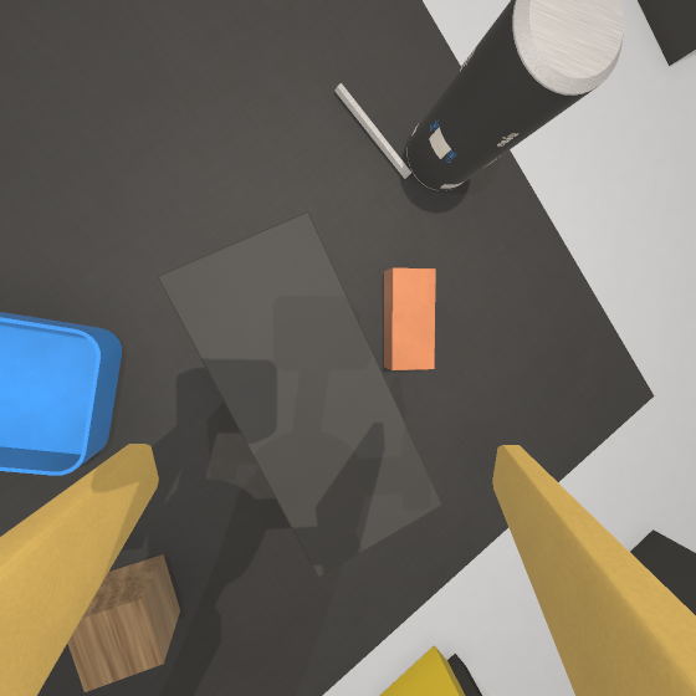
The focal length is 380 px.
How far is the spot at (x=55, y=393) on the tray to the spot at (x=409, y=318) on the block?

24 centimetres.

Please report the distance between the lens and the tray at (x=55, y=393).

24.6 centimetres.

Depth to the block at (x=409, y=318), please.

27.1 centimetres.

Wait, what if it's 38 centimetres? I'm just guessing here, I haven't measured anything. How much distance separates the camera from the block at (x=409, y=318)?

27.1 centimetres.

